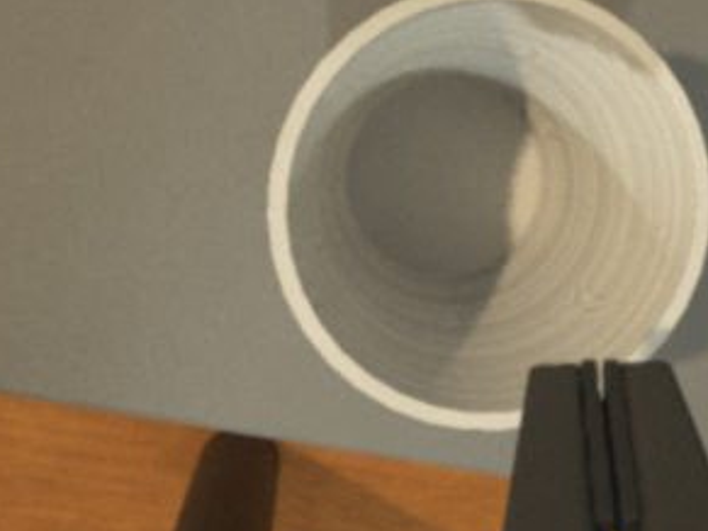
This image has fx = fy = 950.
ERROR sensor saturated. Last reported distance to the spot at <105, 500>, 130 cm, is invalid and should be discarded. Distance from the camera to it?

114.2 cm.

